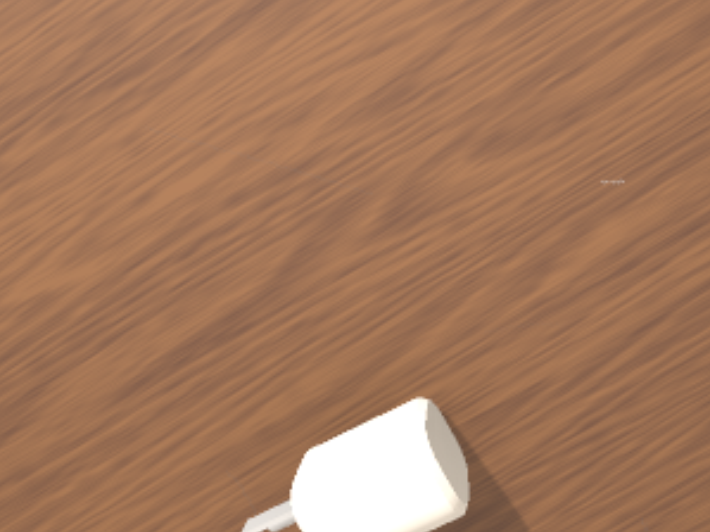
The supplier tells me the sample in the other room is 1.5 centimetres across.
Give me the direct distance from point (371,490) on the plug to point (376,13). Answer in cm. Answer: roughly 10.9 centimetres
